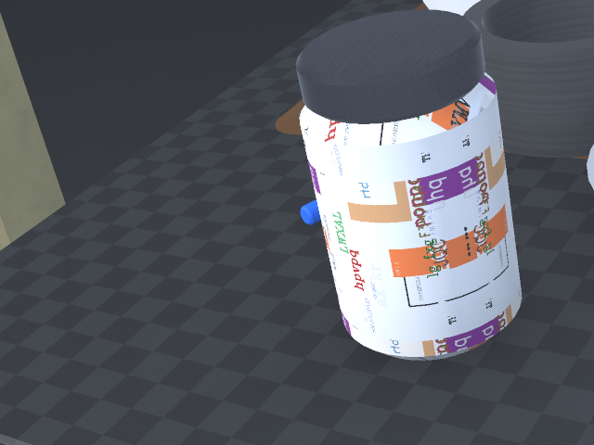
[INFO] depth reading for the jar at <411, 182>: 13 in
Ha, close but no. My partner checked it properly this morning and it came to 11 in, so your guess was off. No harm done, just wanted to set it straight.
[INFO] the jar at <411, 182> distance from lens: 11 in
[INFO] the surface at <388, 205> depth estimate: 11 in
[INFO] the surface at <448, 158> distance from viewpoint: 11 in
